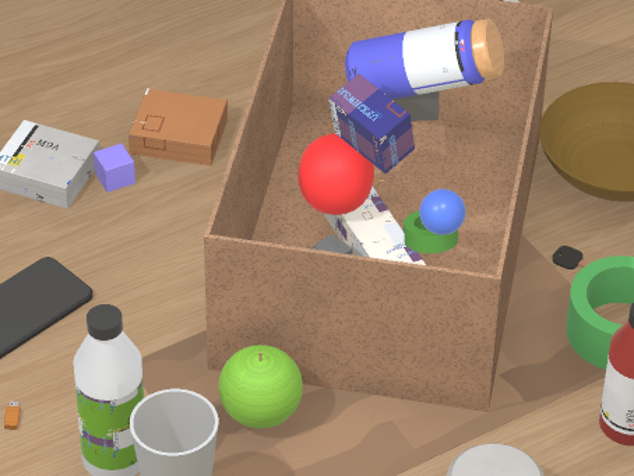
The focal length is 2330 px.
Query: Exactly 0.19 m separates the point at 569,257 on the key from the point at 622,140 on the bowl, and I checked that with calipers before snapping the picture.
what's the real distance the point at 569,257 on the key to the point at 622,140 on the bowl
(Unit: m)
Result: 0.19 m.
